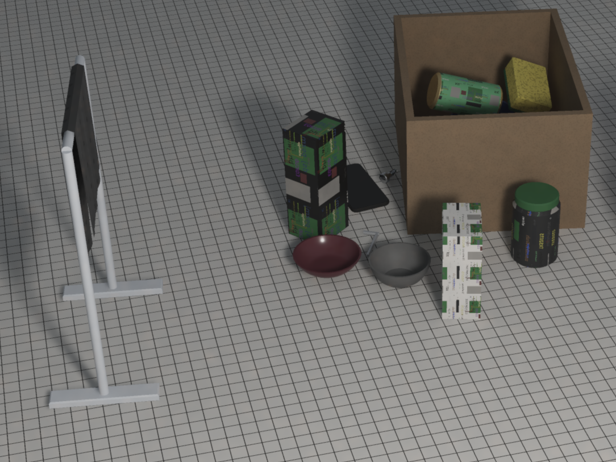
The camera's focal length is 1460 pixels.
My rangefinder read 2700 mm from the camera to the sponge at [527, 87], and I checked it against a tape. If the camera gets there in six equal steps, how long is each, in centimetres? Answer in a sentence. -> Going by the figure you gave, it's 45 cm.
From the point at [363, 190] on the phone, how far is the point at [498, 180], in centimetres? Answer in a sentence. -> A straight line from the point at [363, 190] on the phone to the point at [498, 180] would be 28 cm long.
